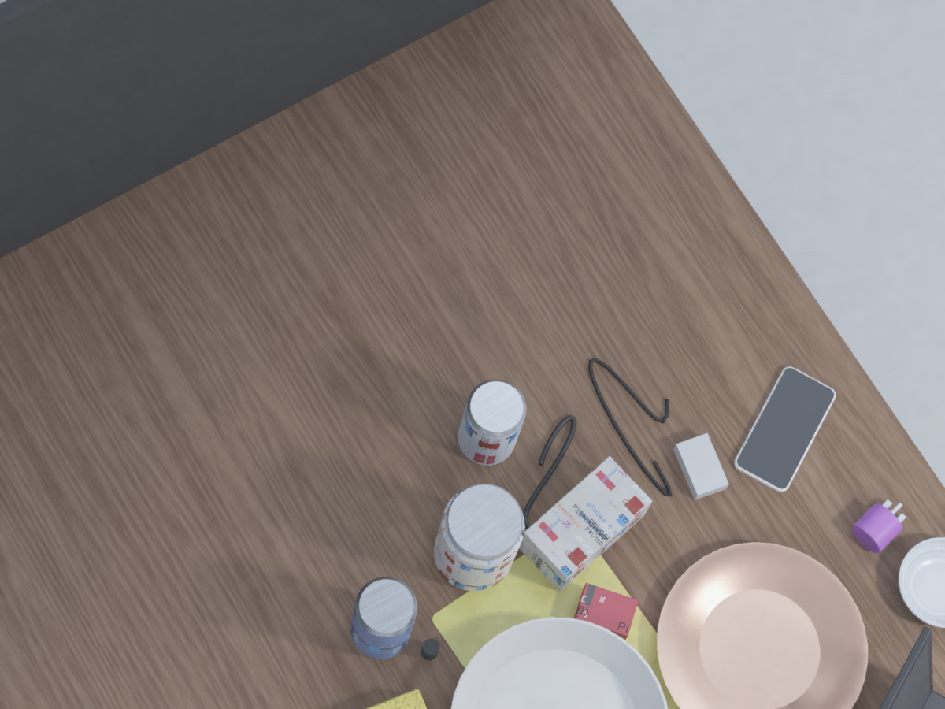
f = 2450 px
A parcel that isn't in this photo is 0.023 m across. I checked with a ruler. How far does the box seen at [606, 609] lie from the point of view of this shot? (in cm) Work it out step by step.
Real size ≈ 4.0 cm
Edges: (600, 626), (612, 591)
Apparent size = sqrt((612 - 600)^2 + (626 - 591)^2) = 37 px
Depth = focal length * real size / apparent size = 2450 * 4.0 / 37 = 264.9 cm
